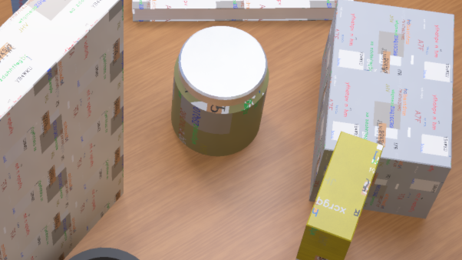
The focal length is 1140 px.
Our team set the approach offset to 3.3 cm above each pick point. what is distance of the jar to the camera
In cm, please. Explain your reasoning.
Physical size ≈ 8.4 cm
Edge pixels: (172, 87), (265, 94)
Size in pixels = √((265 - 172)² + (94 - 87)²) = 93 px
Depth = focal length × physical size / size in pixels = 1140 × 8.4 / 93 = 103.0 cm
